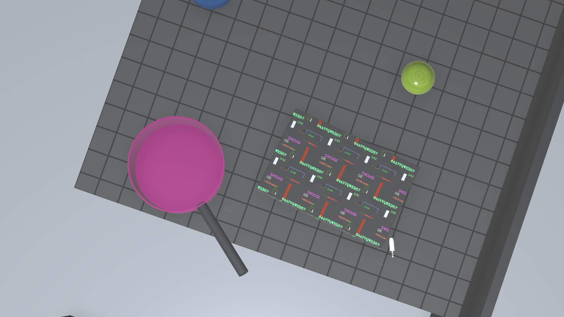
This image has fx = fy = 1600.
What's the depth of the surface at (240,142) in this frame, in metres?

The surface at (240,142) sits 3.4 m from the camera.

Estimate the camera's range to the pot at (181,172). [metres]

Measured from the camera, the pot at (181,172) is 3.4 m away.

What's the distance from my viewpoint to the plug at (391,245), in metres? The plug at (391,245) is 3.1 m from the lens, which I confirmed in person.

The plug at (391,245) sits 3.1 m from the camera.

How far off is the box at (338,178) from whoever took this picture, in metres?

The distance between the lens and the box at (338,178) is 3.1 m.

